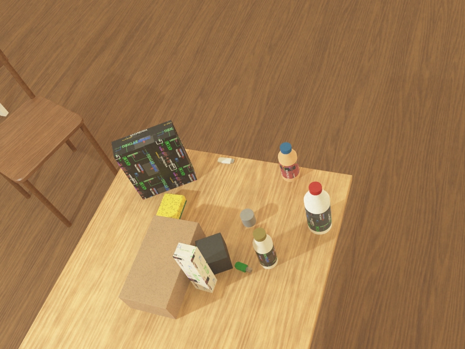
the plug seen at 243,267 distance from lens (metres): 1.153
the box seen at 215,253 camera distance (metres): 1.132
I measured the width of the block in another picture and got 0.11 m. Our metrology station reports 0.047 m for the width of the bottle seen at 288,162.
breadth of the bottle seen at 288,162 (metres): 0.047
